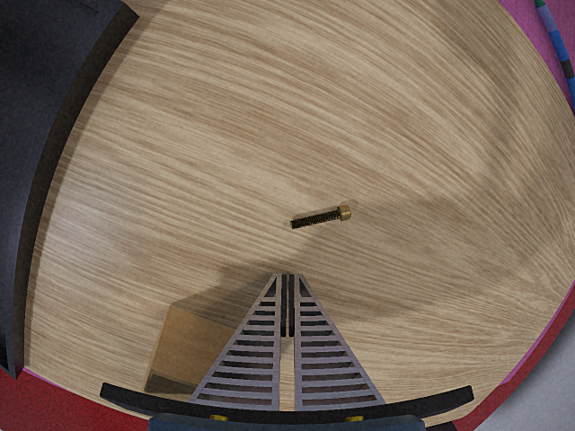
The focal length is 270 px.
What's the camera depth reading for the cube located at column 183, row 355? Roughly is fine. 9 centimetres
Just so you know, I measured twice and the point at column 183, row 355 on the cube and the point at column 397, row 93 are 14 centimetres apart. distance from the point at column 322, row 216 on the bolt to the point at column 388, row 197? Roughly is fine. 3 centimetres
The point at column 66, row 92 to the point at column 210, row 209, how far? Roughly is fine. 7 centimetres
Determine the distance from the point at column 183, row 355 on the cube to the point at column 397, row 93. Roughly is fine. 14 centimetres
